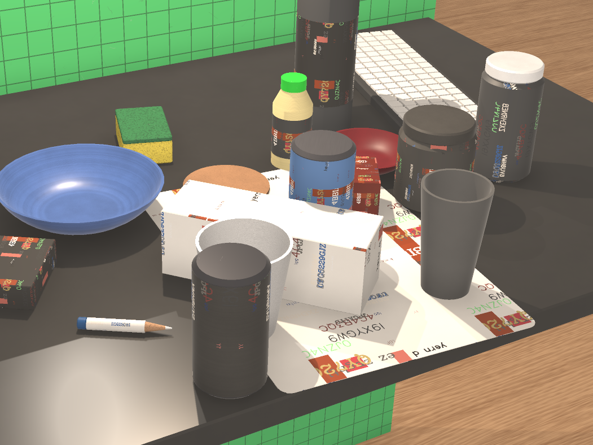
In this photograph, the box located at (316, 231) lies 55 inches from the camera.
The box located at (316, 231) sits 55 inches from the camera.
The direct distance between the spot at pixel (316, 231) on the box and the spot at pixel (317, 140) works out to 6 inches.
